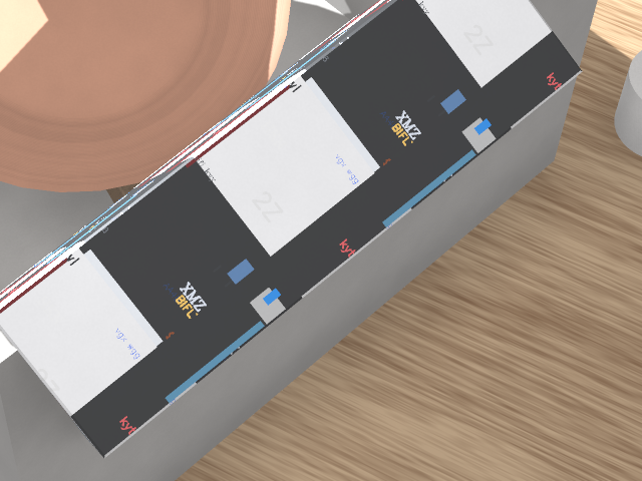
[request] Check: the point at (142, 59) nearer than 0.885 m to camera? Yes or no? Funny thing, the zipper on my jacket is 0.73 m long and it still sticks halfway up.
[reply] Yes.
